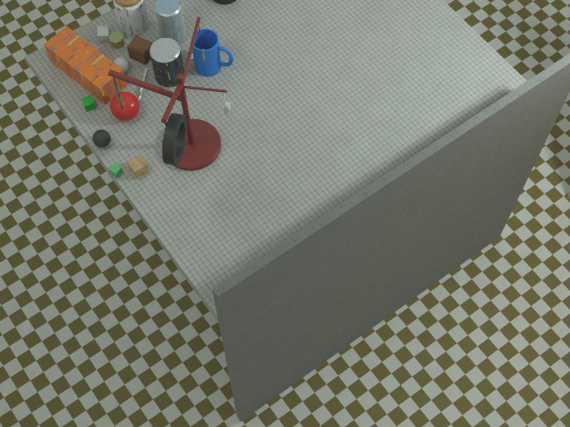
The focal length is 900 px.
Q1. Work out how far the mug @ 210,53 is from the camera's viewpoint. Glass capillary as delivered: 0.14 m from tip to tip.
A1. around 2.18 m

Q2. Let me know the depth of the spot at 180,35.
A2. around 2.27 m

